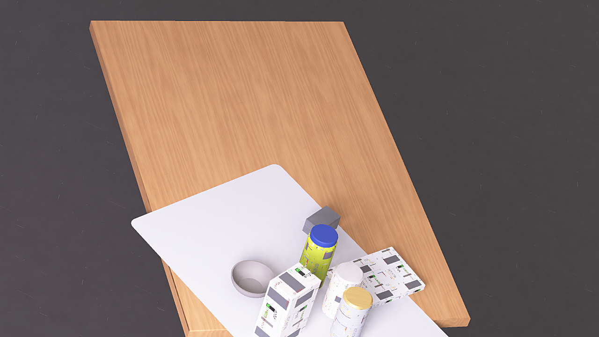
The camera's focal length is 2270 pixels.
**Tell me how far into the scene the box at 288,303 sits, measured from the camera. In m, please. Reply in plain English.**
The box at 288,303 sits about 4.75 m away.

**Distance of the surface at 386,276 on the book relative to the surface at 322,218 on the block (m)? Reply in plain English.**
Around 0.2 m.

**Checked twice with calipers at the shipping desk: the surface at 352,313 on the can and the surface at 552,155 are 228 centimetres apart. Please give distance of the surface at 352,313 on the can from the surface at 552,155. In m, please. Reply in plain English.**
It comes to 2.28 m.

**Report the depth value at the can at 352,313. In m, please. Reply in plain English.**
4.82 m.

